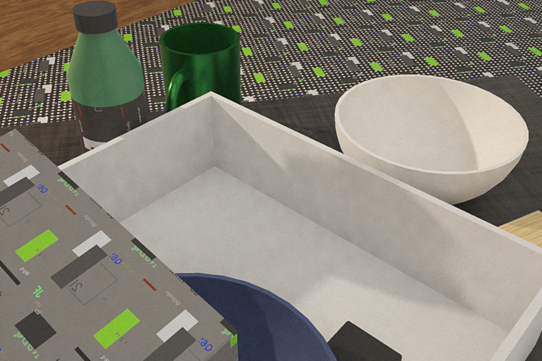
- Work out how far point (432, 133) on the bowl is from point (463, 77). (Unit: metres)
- 2.325 m.
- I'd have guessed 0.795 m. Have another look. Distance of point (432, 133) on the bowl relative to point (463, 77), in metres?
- 2.325 m.
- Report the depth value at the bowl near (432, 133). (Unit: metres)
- 0.566 m.
